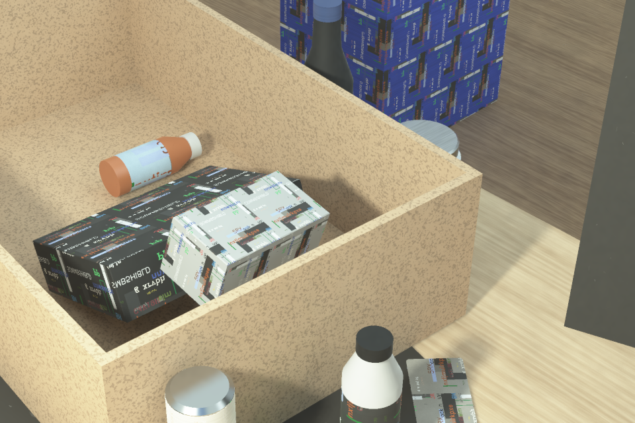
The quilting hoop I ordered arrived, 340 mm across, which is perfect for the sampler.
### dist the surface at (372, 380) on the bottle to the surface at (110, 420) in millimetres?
approximately 208 mm

